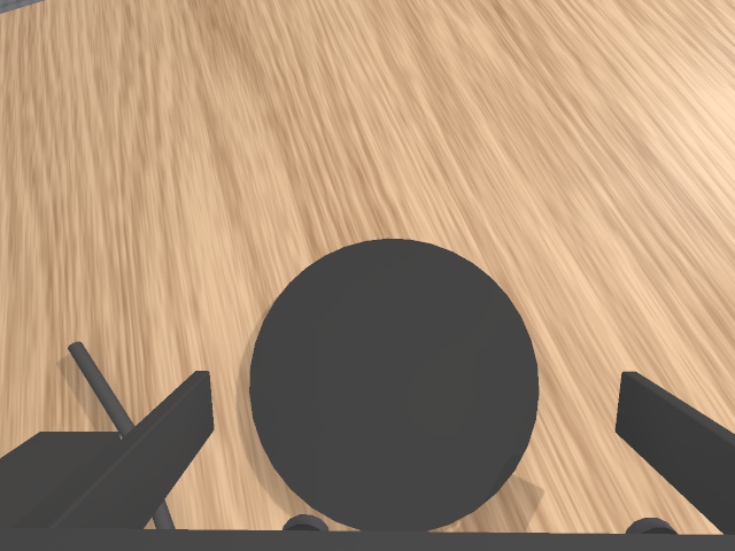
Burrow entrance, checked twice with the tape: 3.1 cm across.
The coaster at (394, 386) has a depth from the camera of 12.4 cm.
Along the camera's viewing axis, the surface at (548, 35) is 18 cm out.
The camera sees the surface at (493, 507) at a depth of 11.2 cm.
